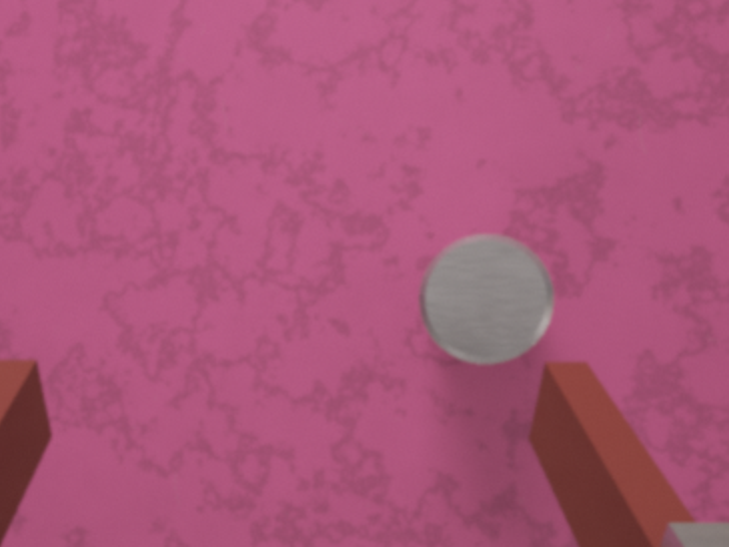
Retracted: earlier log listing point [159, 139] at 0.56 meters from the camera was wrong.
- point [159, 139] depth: 0.57 meters
